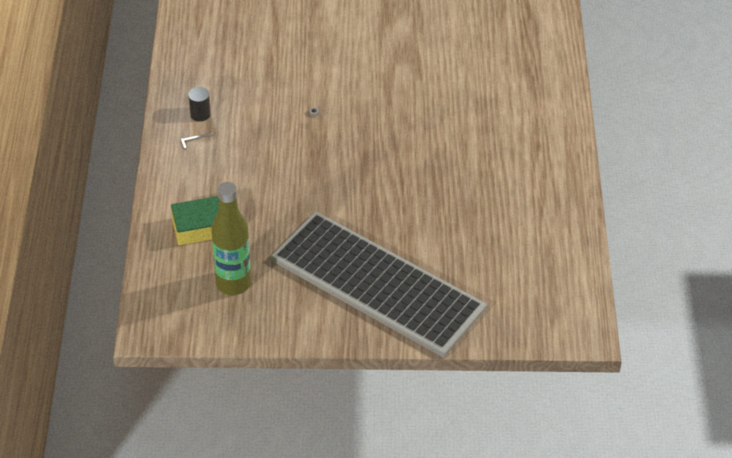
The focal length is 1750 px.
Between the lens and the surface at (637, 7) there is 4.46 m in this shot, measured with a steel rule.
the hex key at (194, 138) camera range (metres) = 3.19
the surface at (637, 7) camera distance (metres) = 4.46
